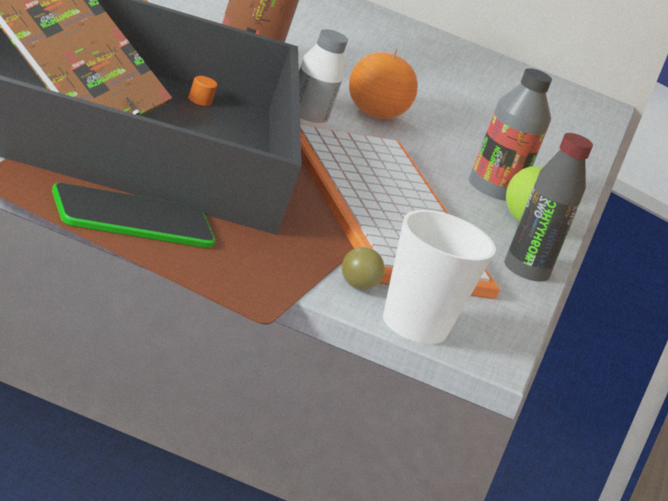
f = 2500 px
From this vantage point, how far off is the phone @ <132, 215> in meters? 2.27 m.
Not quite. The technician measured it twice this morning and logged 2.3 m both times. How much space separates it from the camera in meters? 2.3 m.
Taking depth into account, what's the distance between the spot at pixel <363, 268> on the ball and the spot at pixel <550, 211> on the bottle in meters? 0.23 m.
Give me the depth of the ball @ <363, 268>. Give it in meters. 2.31 m.
